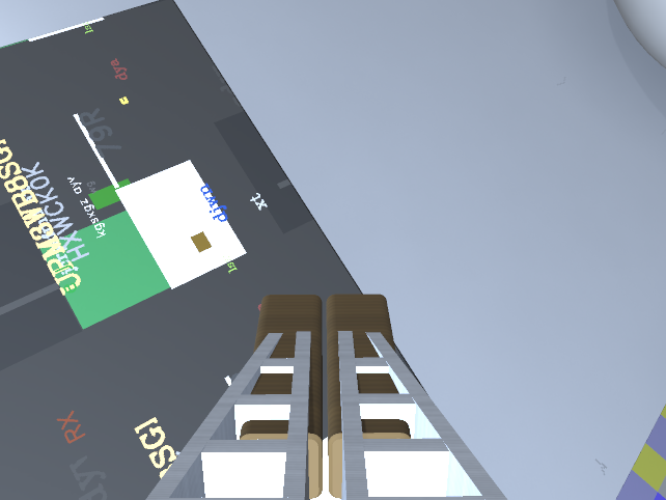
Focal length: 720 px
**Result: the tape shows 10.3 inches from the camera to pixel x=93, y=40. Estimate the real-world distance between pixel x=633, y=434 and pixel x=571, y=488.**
1.6 inches.

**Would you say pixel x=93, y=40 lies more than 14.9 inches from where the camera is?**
No.

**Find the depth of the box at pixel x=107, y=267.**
9 inches.

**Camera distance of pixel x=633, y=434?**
12.5 inches.

